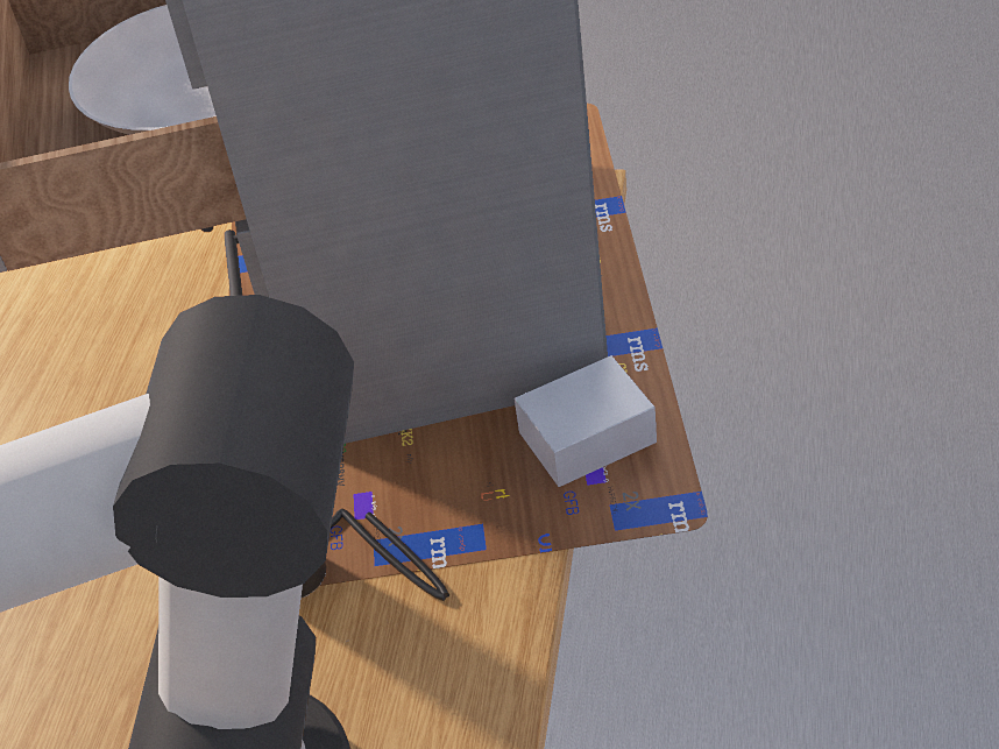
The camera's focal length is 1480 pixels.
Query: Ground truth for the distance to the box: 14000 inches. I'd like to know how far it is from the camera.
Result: I think there's been a mix-up: it looks like 46 inches, not 14000 inches.
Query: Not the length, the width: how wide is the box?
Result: 3.9 inches
